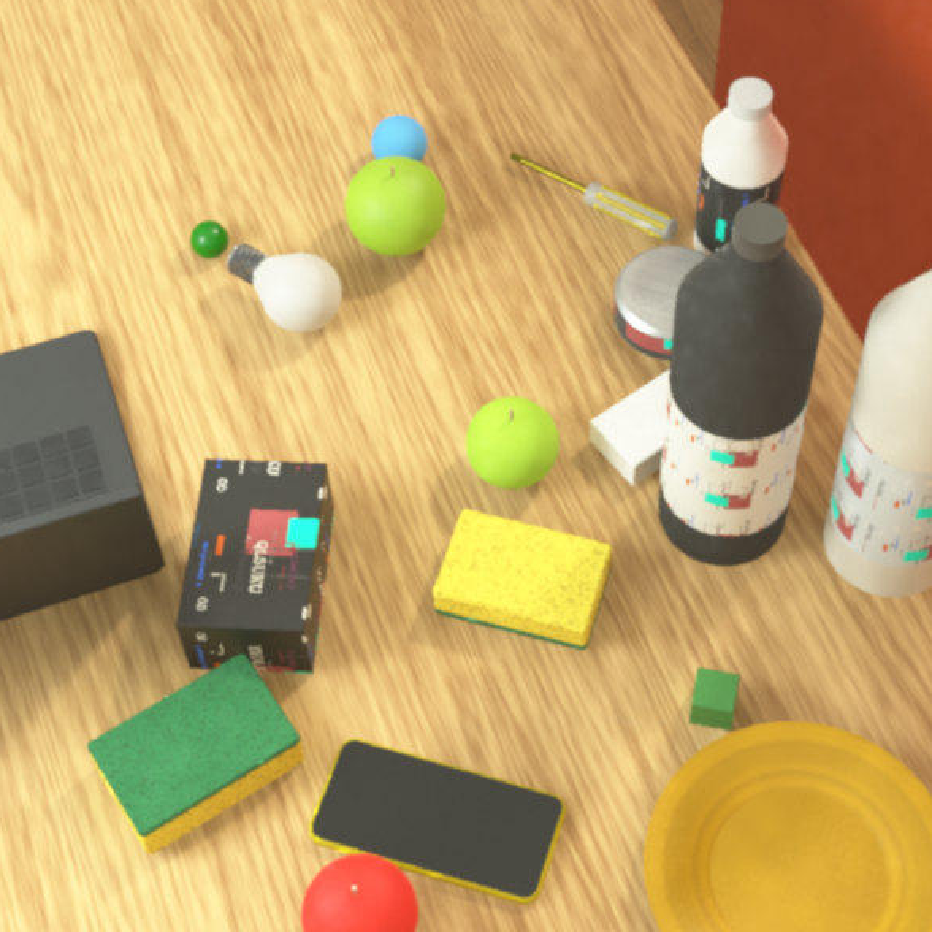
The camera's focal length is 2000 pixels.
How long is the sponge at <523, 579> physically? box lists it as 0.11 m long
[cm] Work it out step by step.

Actual span ≈ 11.0 cm (your figure)
Answer: 11.0 cm
